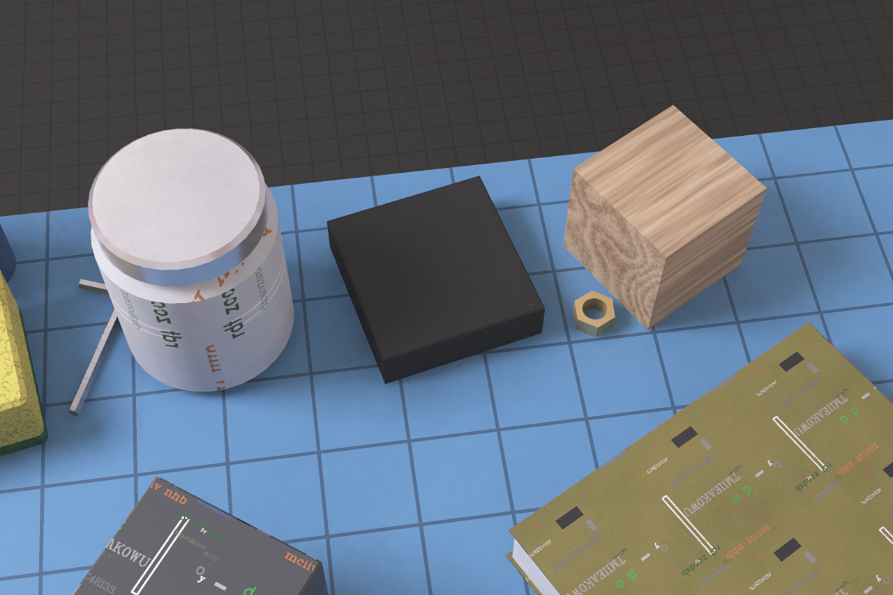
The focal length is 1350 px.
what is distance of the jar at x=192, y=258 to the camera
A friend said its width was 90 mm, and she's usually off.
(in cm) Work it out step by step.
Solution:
Physical span ≈ 6.9 cm
Opposite edges: (108, 292), (279, 226)
Span in the image = √((279 - 108)² + (292 - 226)²) = 183 px
Distance = focal length · physical span / span in the image = 1350 · 6.9 / 183 = 50.9 cm
